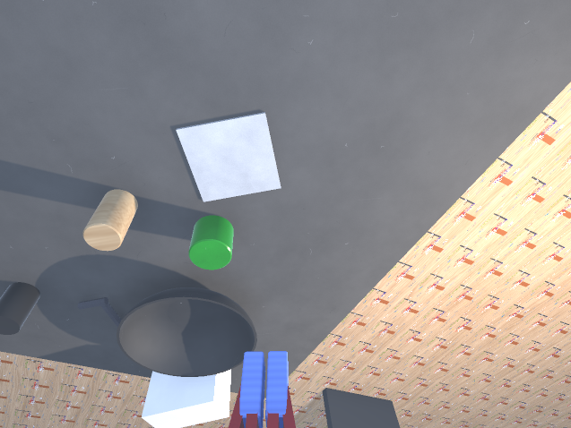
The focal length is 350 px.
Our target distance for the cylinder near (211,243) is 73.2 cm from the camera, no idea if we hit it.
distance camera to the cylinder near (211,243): 34 cm
